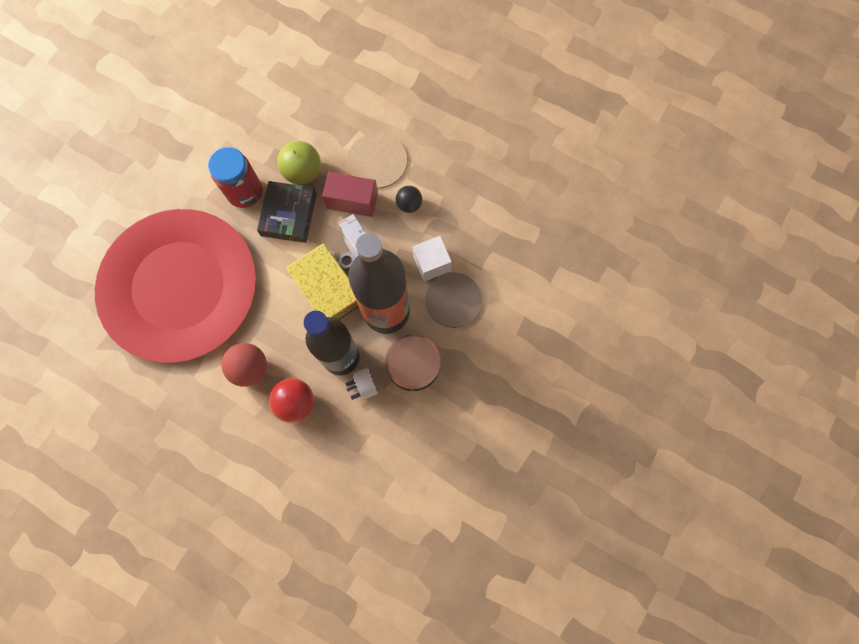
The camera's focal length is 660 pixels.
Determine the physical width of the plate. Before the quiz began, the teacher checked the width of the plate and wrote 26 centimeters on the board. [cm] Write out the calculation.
Physical span = 26.0 cm (from the question)
No estimate is needed, so the answer is 26.0 cm.
